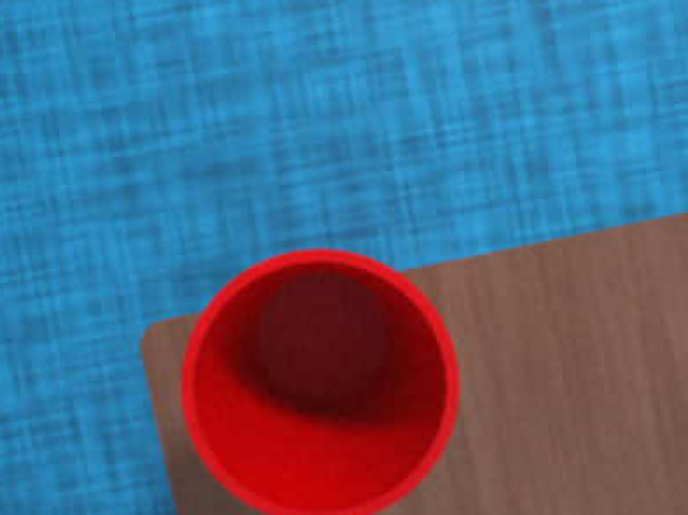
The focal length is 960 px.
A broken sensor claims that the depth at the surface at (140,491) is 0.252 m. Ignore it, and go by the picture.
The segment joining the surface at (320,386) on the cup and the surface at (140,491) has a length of 0.069 m.
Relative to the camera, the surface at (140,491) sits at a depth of 0.313 m.
